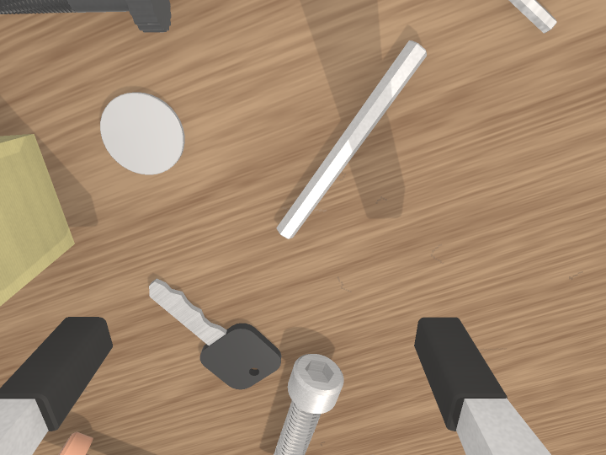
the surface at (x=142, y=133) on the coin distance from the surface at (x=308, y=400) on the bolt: 4 in
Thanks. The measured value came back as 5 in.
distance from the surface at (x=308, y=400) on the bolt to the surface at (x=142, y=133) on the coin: 5 in
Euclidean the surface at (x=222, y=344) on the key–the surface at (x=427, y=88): 5 in
